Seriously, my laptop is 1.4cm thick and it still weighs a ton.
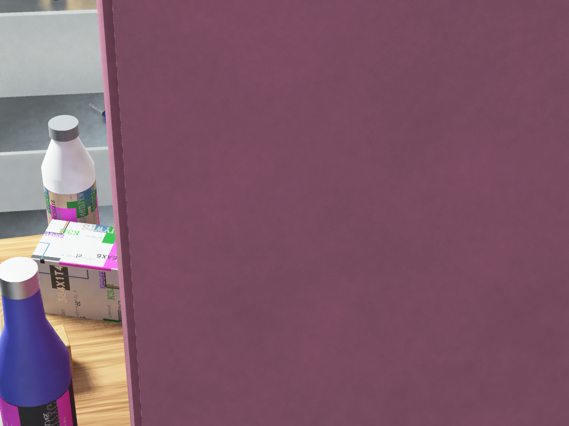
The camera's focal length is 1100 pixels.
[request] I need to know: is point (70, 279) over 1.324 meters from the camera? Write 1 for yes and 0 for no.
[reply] 0
